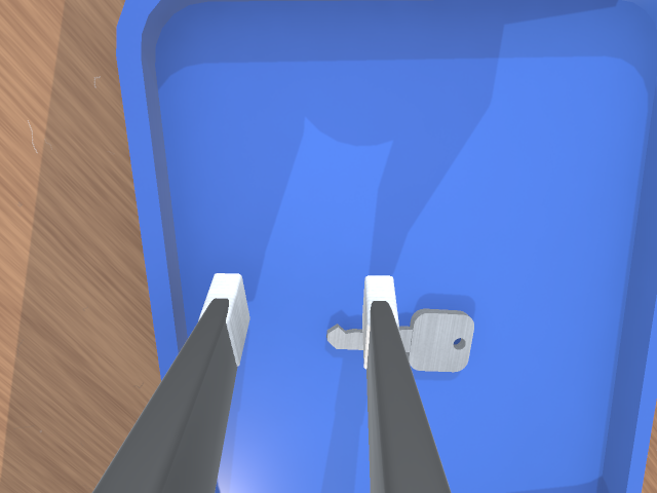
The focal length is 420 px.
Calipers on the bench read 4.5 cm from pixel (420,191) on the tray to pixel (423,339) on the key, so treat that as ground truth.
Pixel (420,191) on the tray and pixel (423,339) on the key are 4.5 cm apart.
